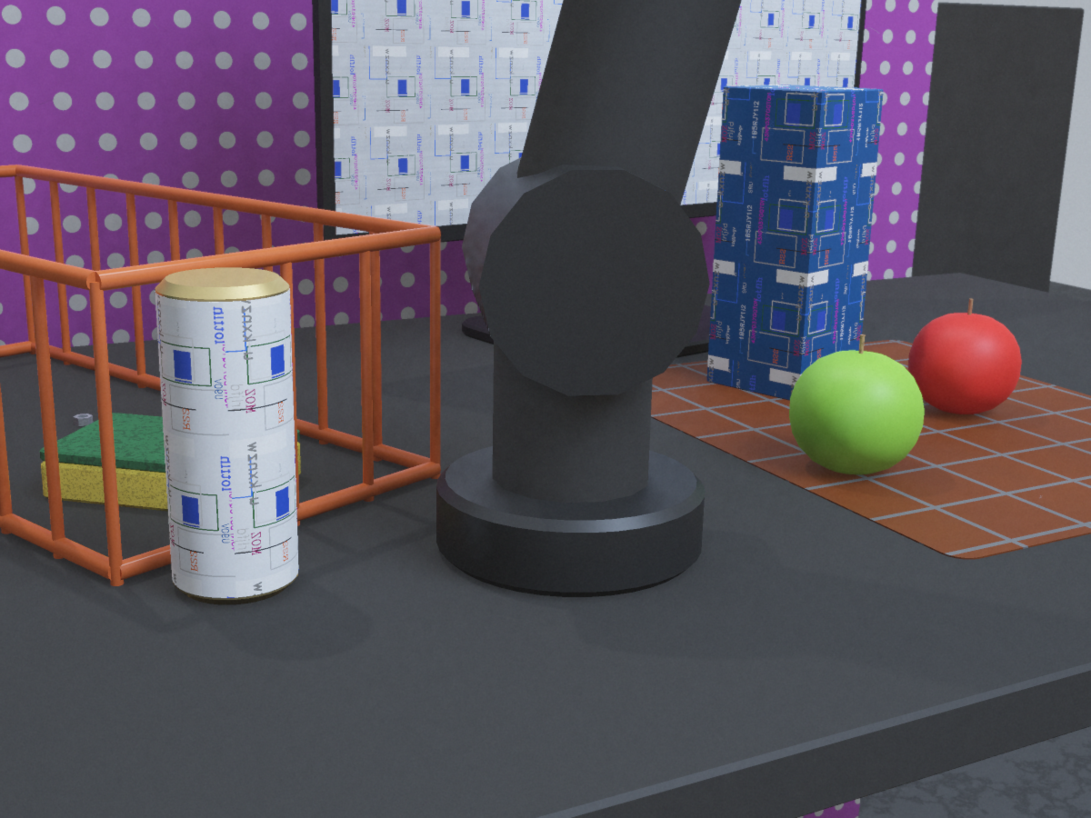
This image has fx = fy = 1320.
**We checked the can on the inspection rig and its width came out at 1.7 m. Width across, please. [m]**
Roughly 0.052 m. The 1.7 m figure must have the wrong number or unit.

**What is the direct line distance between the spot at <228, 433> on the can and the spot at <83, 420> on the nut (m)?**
0.303 m

